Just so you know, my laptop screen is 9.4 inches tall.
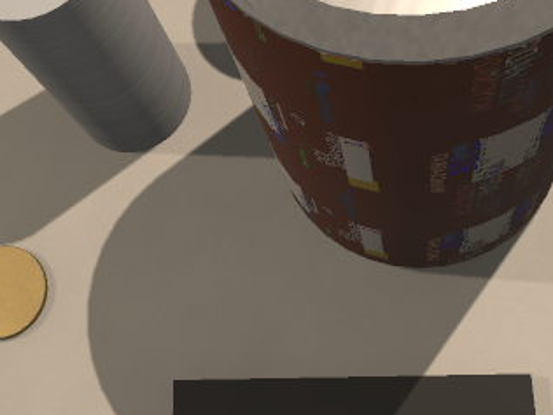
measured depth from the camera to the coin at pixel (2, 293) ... 9.2 inches.
